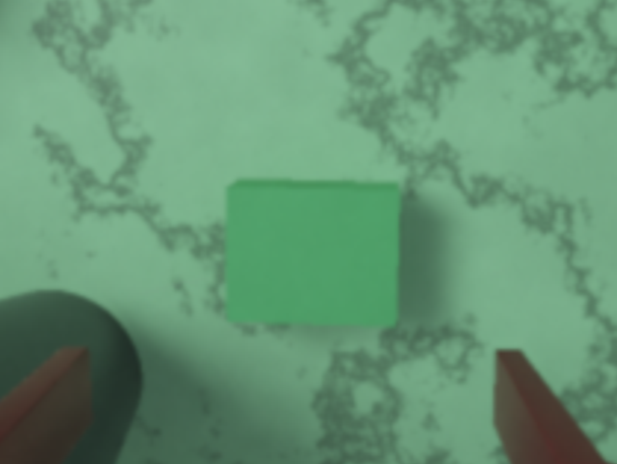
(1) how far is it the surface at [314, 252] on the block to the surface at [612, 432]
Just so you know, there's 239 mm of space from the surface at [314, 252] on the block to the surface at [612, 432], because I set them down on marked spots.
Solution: It comes to 239 mm.
